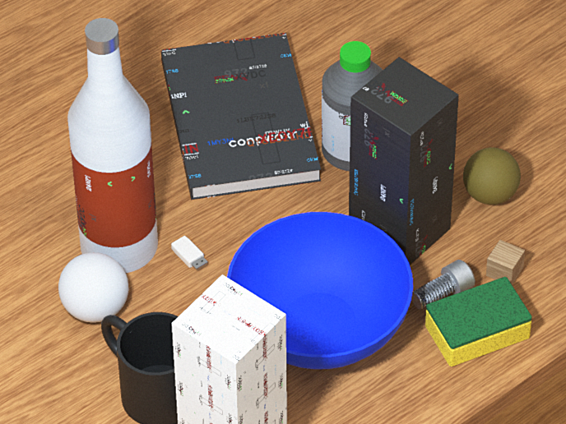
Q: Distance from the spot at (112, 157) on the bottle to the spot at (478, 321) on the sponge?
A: 0.38 m
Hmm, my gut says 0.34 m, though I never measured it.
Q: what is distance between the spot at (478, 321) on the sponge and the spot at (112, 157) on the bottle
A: 0.38 m
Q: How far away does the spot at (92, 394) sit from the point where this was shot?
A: 2.56 m
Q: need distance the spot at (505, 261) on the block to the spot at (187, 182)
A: 0.33 m
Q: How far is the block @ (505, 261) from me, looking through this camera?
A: 2.63 m
